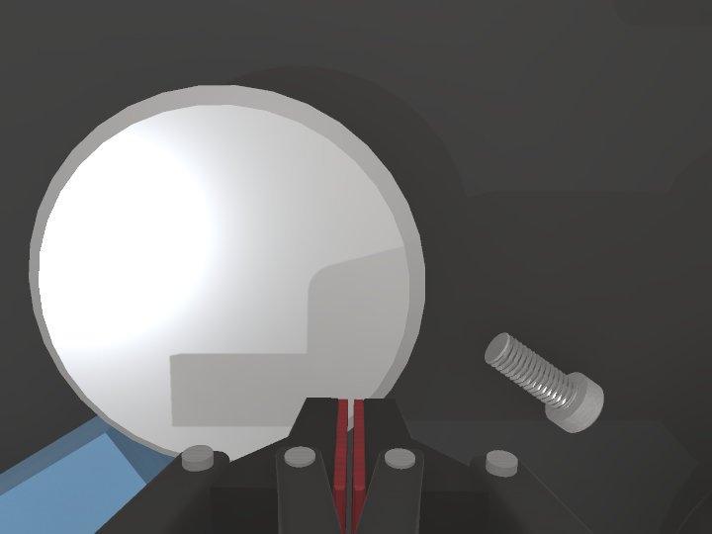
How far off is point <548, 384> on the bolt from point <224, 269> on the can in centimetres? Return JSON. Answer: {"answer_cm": 9}
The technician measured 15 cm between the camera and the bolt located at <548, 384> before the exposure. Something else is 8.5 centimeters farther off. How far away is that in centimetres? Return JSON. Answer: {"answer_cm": 23.5}
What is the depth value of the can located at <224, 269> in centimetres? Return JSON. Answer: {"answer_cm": 11.8}
